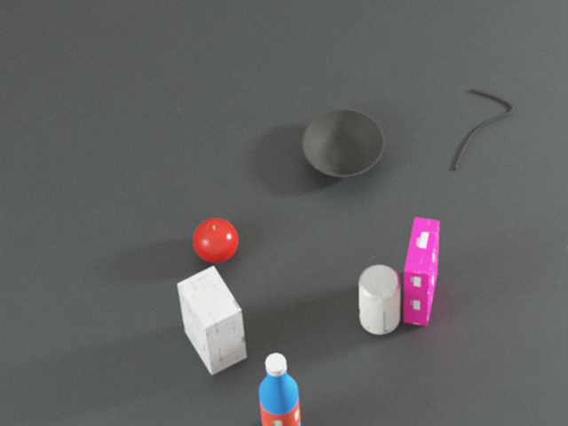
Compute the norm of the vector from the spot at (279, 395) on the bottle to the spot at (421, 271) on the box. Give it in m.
0.31 m

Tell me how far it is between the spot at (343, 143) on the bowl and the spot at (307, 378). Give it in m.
0.46 m

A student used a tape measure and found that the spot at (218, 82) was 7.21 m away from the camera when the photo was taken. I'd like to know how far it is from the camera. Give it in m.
7.21 m

